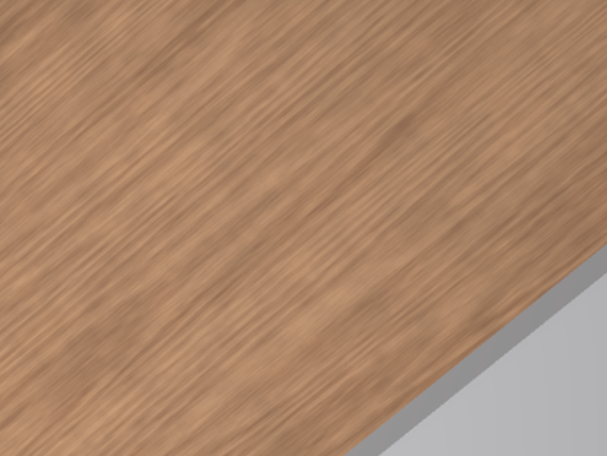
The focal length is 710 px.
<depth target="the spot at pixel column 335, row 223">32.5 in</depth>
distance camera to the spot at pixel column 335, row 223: 32.5 in
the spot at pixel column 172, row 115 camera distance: 32.8 in
